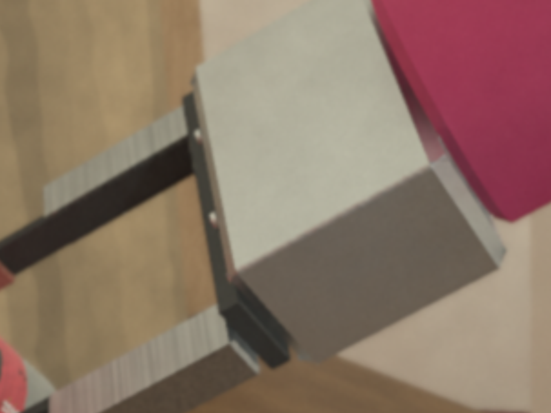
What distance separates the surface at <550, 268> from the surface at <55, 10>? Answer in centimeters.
48.3 cm
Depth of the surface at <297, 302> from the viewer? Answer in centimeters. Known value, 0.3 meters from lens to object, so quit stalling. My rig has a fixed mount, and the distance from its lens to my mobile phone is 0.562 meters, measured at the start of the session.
30 cm
